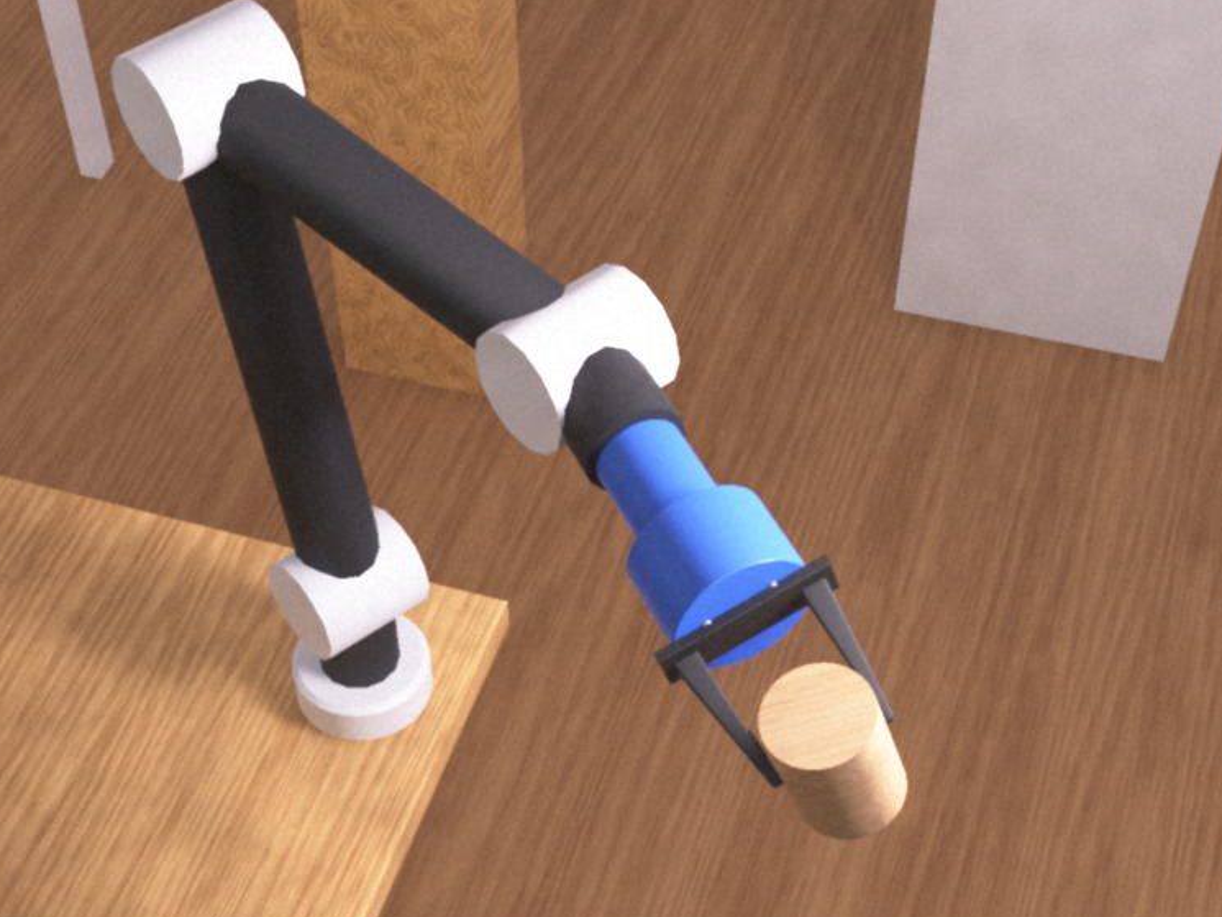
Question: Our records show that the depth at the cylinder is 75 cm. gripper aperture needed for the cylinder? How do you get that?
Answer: Distance from the camera: about 75.0 cm (given)
Edge pixels: (779, 773), (887, 730)
Size in the image = sqrt((887 - 779)^2 + (773 - 730)^2) = 116 px
Focal length: about 2090 px
Real size = distance from the camera * size in the image / focal length = 75.0 * 116 / 2090 = 4.2 cm
